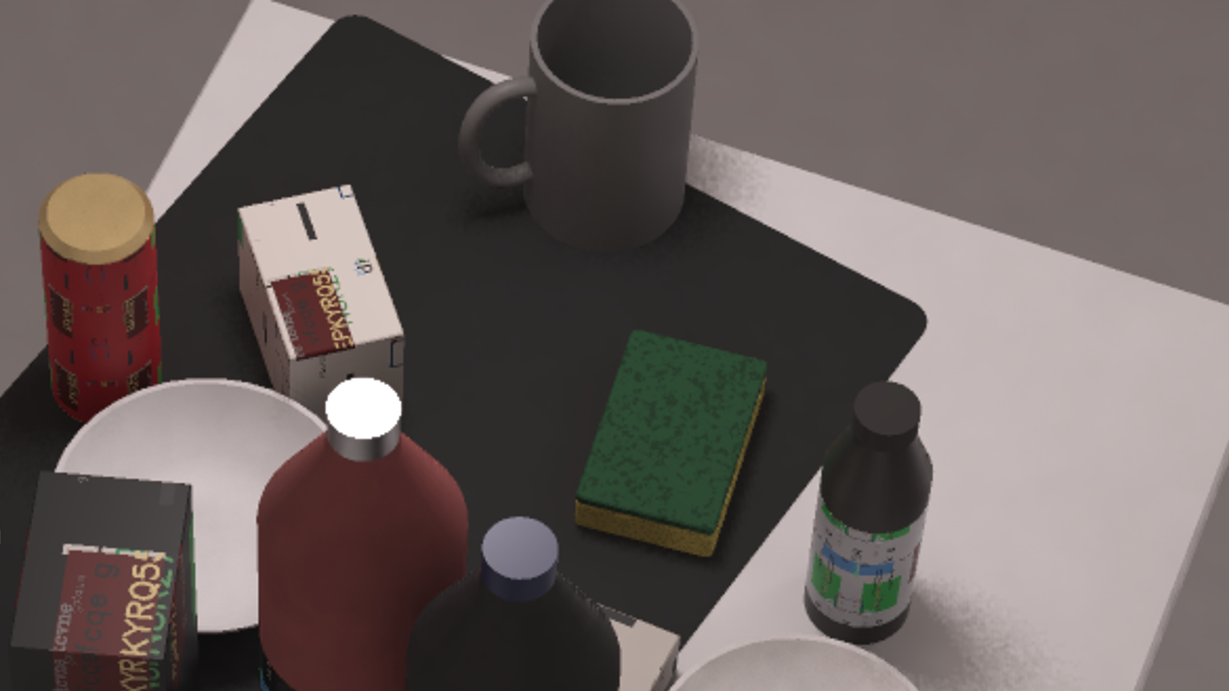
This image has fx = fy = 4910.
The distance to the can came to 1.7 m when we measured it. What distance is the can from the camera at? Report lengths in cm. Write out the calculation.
Depth ≈ 170.0 cm (from the question)
There's nothing to calculate: the depth is 170.0 cm.
